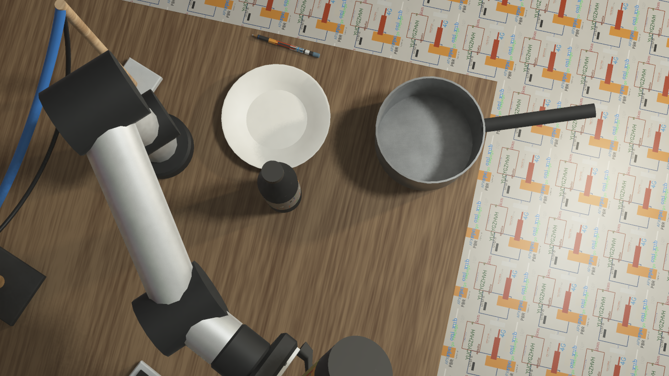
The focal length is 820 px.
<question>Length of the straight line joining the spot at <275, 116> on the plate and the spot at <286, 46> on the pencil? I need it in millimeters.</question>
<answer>122 millimetres</answer>
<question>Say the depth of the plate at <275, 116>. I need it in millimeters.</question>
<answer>1374 millimetres</answer>
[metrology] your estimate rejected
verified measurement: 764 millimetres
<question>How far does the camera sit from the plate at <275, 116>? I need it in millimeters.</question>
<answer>764 millimetres</answer>
